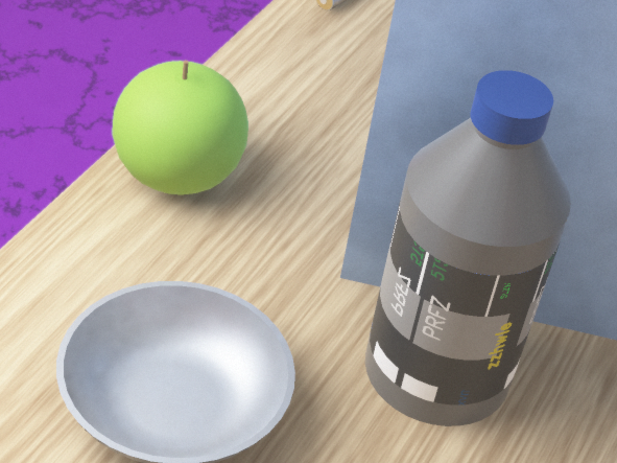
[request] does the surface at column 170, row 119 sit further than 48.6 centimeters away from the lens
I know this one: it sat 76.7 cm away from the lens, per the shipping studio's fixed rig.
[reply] Yes
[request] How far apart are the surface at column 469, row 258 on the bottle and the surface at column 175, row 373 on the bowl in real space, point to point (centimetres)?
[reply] 17
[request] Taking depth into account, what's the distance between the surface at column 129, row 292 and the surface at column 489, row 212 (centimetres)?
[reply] 19.7
